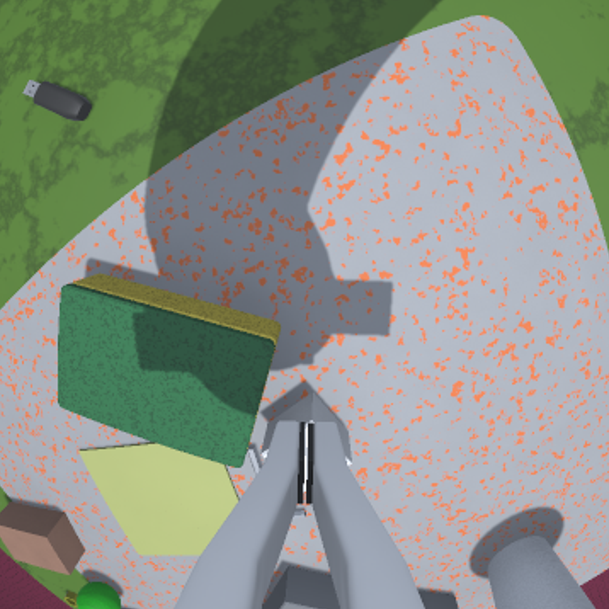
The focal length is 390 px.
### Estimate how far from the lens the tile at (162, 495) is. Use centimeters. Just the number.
20.1

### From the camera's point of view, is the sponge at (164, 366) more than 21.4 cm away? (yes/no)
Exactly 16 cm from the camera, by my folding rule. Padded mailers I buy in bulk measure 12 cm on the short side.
no

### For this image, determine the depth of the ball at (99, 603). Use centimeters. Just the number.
22.1

